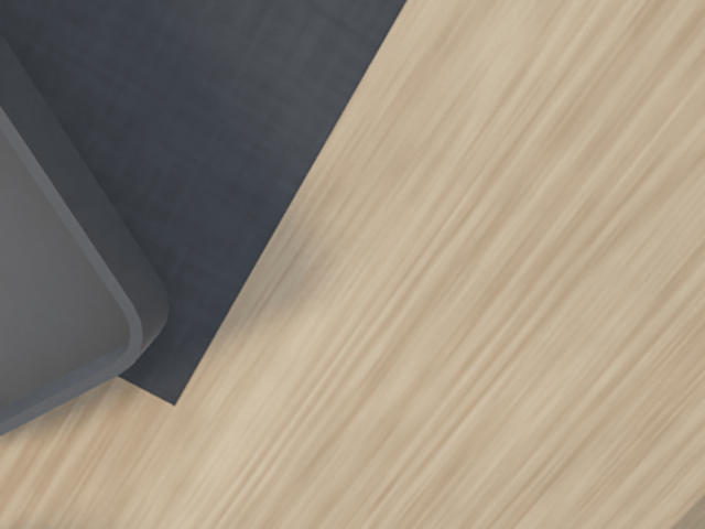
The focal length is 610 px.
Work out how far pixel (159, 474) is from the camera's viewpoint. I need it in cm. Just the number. 25.2
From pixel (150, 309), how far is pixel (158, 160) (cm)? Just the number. 5.3
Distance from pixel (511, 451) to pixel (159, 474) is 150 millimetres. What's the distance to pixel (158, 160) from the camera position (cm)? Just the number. 22.3
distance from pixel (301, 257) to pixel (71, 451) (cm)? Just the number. 13.2
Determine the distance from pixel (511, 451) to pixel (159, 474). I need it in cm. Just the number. 15
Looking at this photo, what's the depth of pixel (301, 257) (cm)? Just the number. 23.2
